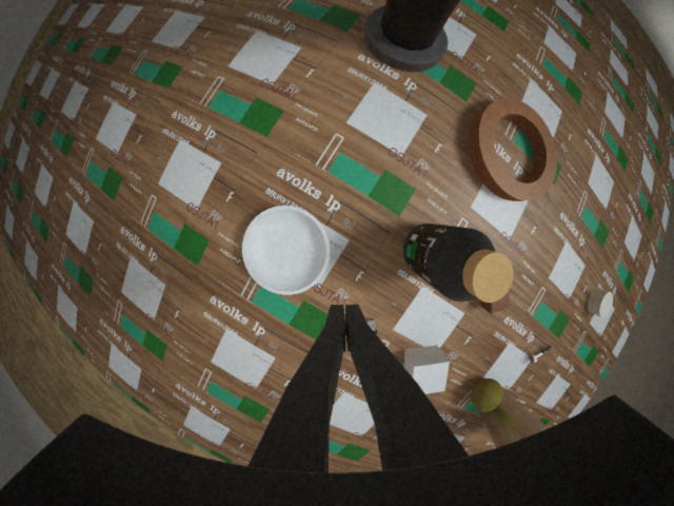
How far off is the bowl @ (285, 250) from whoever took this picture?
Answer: about 0.25 m
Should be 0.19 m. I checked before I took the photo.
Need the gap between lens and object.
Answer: 0.19 m
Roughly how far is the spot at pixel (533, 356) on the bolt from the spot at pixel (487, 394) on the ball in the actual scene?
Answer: about 0.07 m
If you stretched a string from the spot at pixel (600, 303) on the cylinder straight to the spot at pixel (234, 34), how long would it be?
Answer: about 0.448 m
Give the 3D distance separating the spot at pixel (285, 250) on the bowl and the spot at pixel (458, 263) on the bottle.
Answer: about 0.12 m
